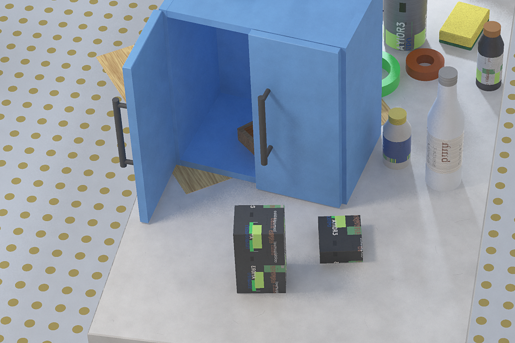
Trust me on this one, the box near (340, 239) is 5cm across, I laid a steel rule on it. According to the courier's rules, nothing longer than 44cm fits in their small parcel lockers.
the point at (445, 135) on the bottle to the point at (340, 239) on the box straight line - 17cm
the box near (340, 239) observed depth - 204cm
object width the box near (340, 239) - 5cm
